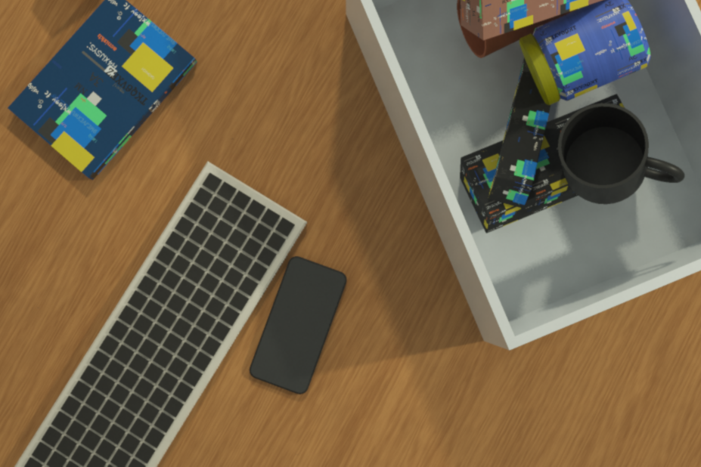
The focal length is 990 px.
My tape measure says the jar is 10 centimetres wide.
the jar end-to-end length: 14 centimetres
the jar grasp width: 10 centimetres
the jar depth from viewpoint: 122 centimetres
